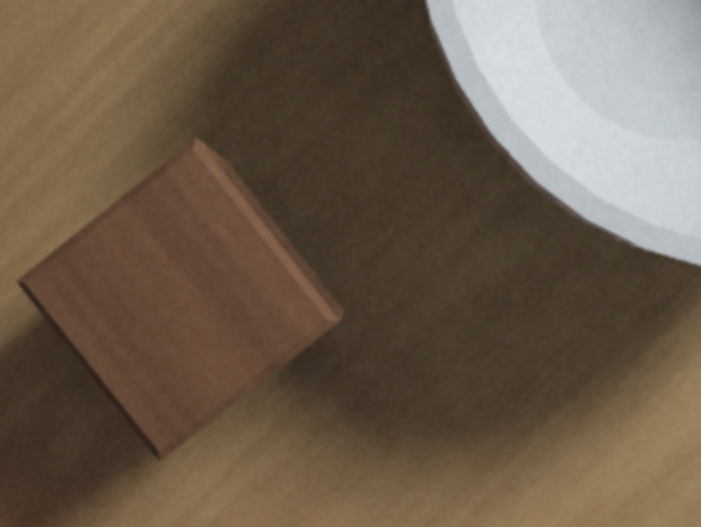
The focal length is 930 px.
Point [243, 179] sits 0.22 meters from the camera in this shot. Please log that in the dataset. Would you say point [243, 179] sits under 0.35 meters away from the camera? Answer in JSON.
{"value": true}
